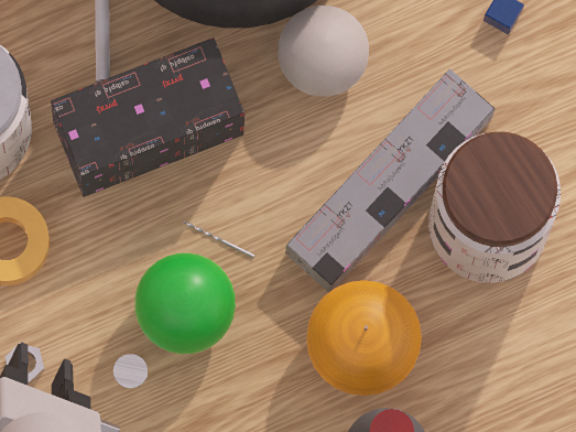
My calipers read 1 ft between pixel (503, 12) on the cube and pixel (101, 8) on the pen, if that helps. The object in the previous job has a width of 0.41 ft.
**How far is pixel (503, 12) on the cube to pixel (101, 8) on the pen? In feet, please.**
1

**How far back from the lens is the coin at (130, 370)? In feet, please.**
12.5

